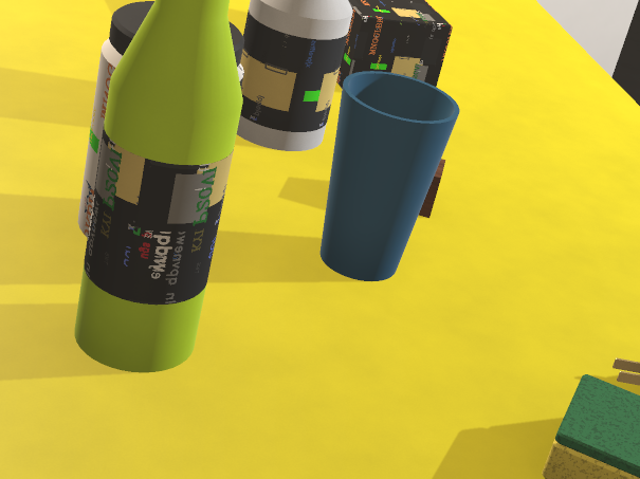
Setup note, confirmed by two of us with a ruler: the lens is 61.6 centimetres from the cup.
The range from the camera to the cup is 61.6 centimetres.
